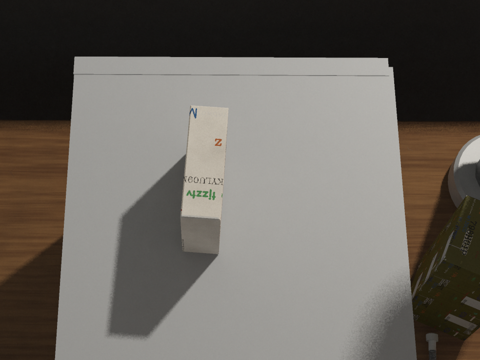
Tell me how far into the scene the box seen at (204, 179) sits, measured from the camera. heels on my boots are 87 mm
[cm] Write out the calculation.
True size ≈ 2.7 cm
Opposite edges: (184, 178), (223, 181)
Size in the image = √((223 - 184)² + (181 - 178)²) = 39 px
Focal length ≈ 970 px
Depth = focal length × true size / size in the image = 970 × 2.7 / 39 = 67.2 cm
